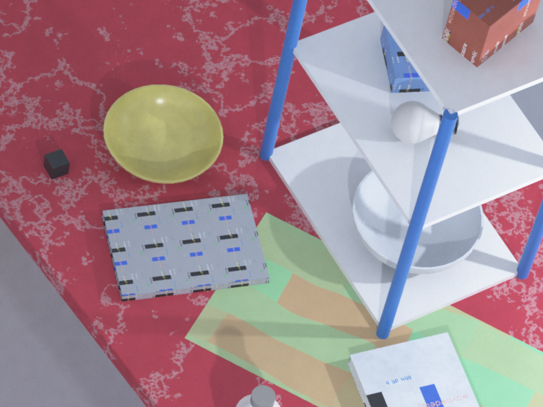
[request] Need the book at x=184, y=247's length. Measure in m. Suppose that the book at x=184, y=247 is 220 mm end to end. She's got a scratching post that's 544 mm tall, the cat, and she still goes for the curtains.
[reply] 0.22 m
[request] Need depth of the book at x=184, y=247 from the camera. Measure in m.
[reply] 4.1 m
